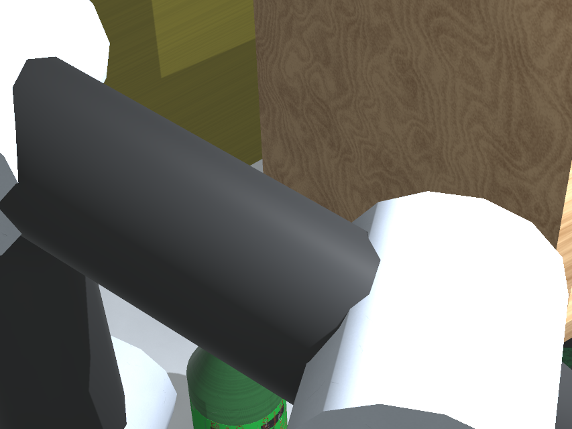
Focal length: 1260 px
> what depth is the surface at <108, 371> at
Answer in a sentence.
The surface at <108, 371> has a depth from the camera of 26.4 inches.
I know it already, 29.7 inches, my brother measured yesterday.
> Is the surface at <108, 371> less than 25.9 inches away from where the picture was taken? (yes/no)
No
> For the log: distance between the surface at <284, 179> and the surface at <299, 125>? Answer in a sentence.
In the real scene, the surface at <284, 179> and the surface at <299, 125> are separated by 2.9 inches, point to point.
